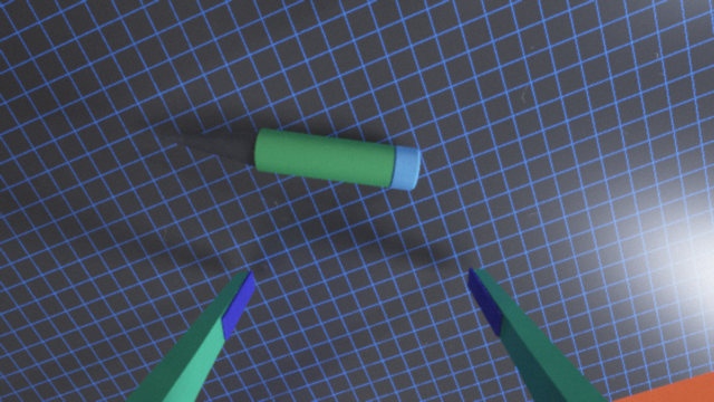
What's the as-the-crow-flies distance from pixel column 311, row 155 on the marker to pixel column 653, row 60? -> Approximately 6.2 inches
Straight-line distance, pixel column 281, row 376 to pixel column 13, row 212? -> Approximately 6.3 inches
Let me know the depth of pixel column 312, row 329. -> Approximately 7.1 inches
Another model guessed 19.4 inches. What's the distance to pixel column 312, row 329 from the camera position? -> Approximately 7.1 inches
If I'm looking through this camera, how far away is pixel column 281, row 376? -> Approximately 7.4 inches
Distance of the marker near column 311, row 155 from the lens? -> Approximately 5.5 inches
